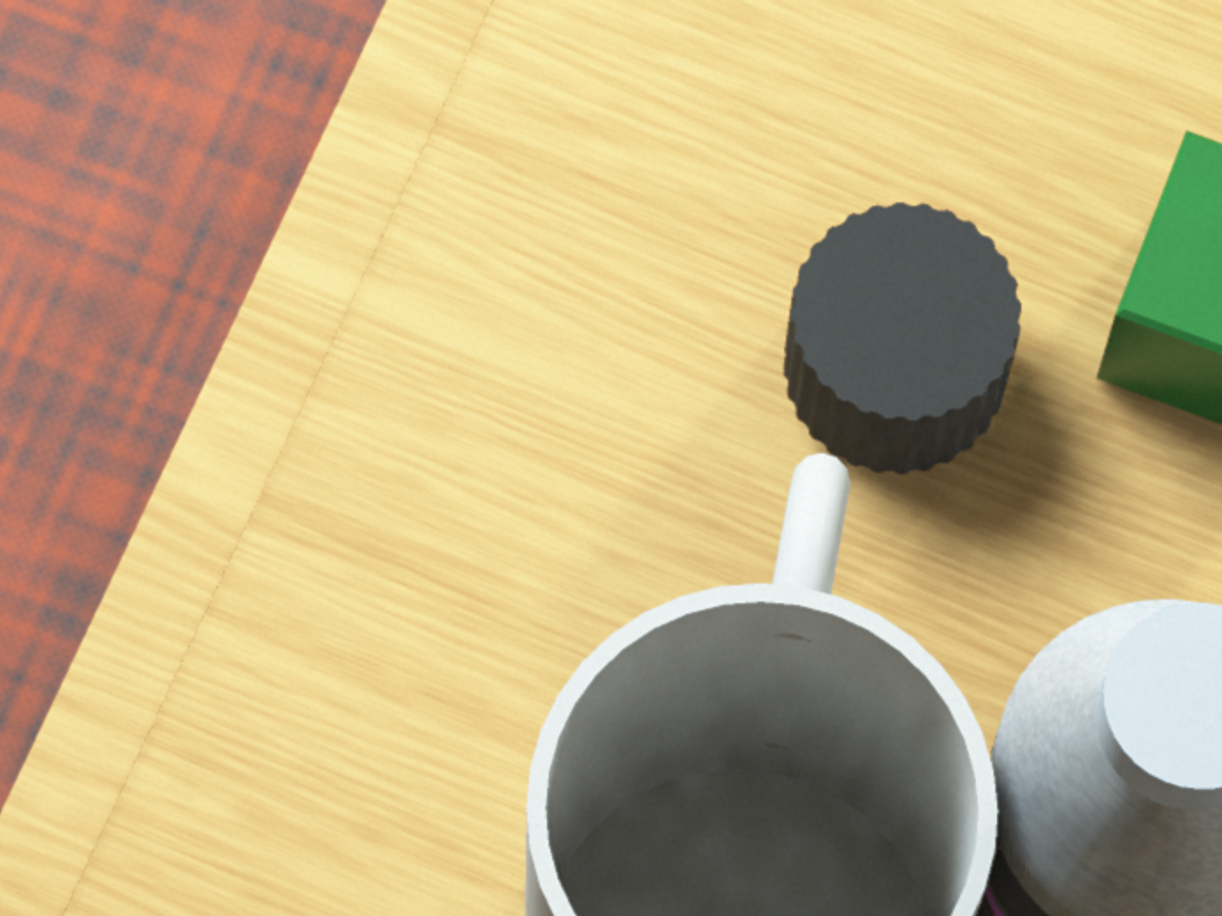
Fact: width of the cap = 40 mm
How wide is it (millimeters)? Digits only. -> 40
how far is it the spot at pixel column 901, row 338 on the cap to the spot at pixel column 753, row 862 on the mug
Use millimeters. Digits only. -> 96
